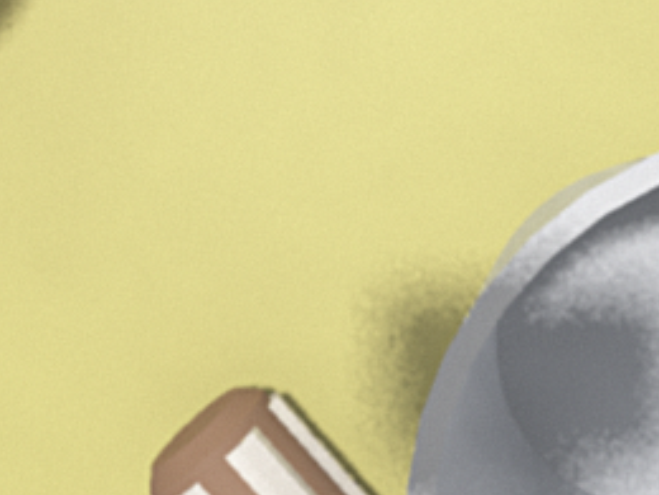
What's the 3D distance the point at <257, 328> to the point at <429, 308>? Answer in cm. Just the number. 3
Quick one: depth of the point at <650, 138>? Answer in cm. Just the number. 20.3
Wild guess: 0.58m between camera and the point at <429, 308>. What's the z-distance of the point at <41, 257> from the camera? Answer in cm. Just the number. 21.2
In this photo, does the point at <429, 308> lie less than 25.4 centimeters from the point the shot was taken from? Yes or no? yes
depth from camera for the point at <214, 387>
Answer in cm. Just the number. 21.4
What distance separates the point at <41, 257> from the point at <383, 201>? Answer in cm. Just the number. 5.9
